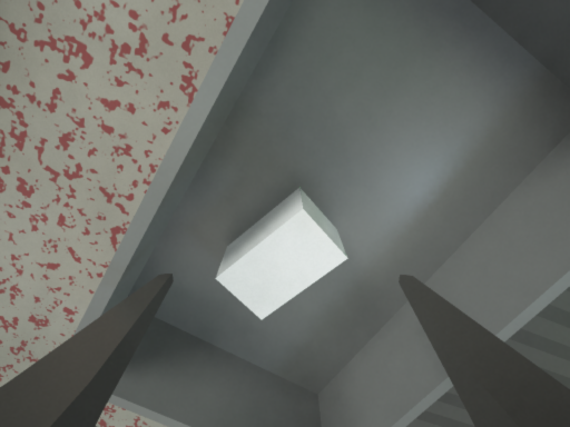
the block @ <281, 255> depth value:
14.5 cm
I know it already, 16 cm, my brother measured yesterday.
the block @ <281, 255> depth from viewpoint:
16 cm
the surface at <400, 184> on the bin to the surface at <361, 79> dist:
6.3 cm
